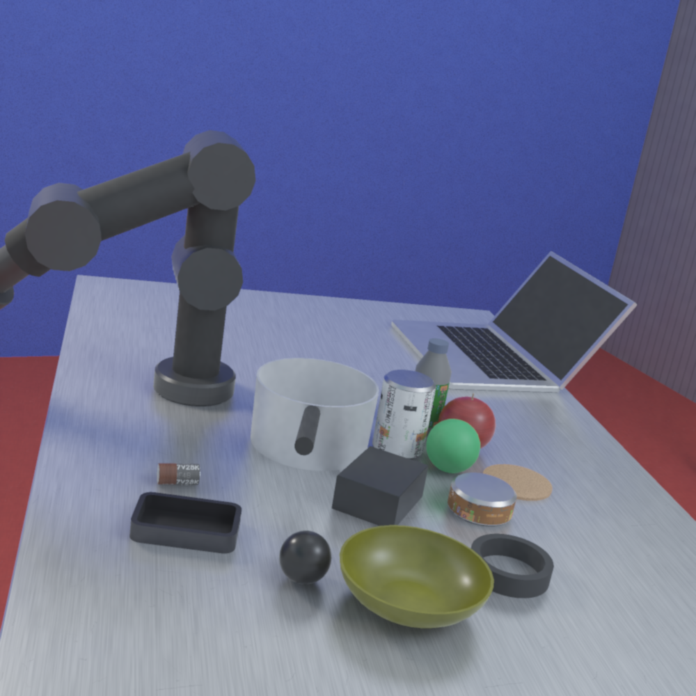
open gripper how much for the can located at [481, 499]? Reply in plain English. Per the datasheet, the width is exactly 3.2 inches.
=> The answer is 3.2 inches.
